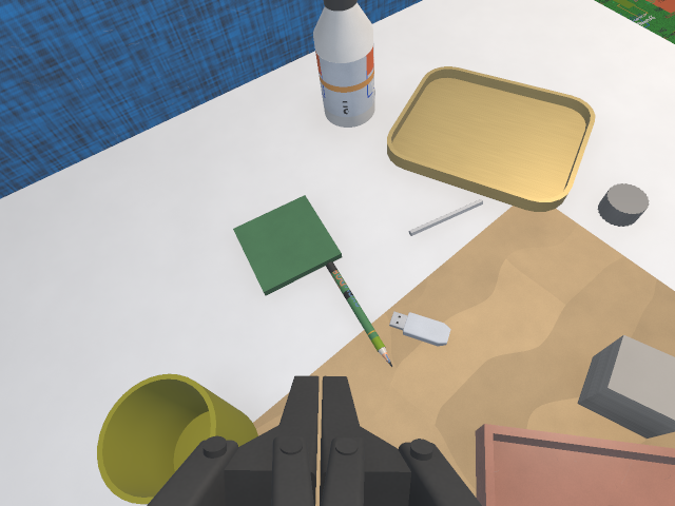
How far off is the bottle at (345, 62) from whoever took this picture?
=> Looks like 0.406 meters.
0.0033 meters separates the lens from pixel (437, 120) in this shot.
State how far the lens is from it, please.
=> Roughly 0.462 meters. The 0.0033 meters figure must have the wrong number or unit.
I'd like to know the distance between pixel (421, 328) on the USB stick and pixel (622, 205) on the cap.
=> Roughly 0.207 meters.
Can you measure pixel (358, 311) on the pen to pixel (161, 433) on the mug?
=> That's roughly 0.168 meters.
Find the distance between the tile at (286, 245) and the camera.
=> The camera is 0.398 meters from the tile at (286, 245).
